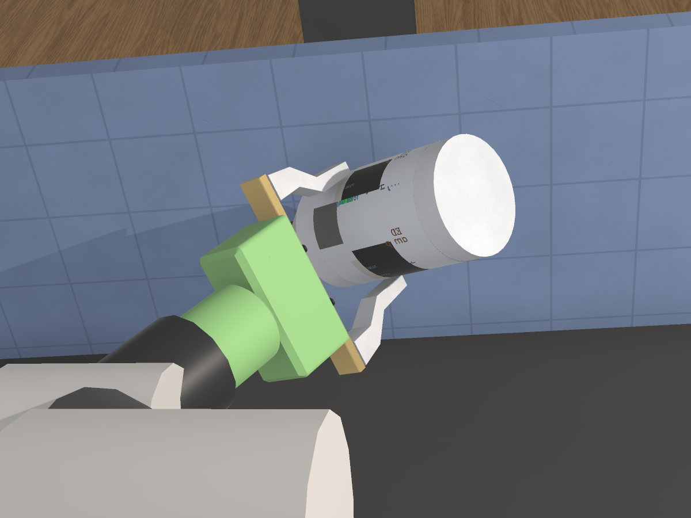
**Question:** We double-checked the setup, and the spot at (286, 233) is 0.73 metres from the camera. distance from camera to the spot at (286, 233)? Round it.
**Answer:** 0.73 metres.

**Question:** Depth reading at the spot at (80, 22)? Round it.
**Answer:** 4.2 metres.

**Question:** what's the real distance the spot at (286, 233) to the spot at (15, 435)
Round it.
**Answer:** 0.4 metres.

